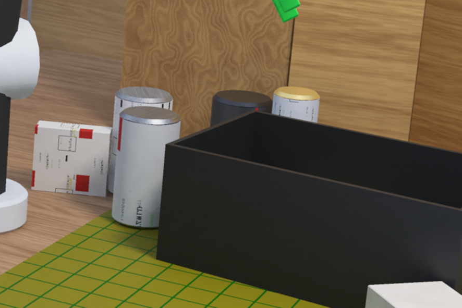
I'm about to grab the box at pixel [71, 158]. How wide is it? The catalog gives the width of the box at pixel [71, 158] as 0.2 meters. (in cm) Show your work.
Real size = 20.0 cm (your figure)
No estimate is needed, so the answer is 20.0 cm.
